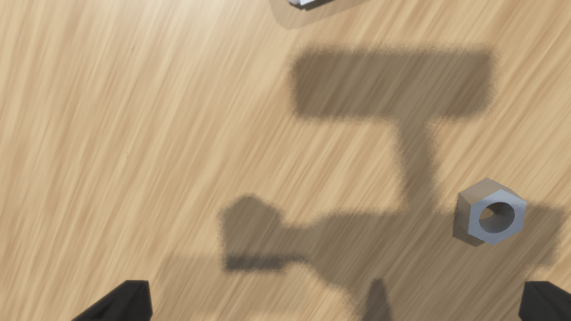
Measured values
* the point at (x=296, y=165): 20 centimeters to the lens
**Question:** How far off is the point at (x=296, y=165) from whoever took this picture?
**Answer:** The depth is 20 centimeters.

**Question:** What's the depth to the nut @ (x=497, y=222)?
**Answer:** 20.7 centimeters.

